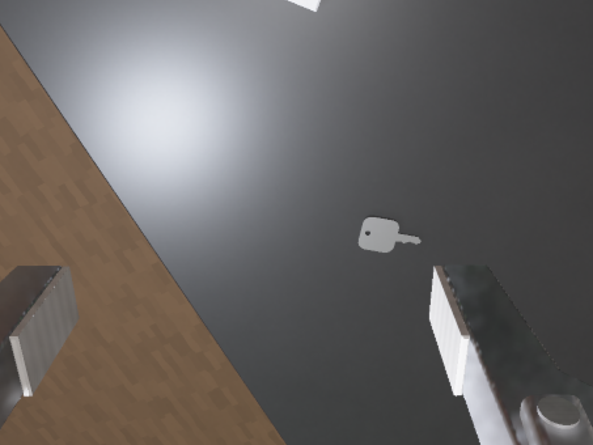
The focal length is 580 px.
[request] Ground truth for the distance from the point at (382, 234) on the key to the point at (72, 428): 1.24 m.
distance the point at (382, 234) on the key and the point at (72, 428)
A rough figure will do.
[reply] 1.24 m
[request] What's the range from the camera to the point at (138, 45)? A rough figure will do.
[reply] 0.34 m
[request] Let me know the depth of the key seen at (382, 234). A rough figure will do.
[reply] 0.39 m
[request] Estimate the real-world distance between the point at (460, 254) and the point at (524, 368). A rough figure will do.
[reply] 0.34 m
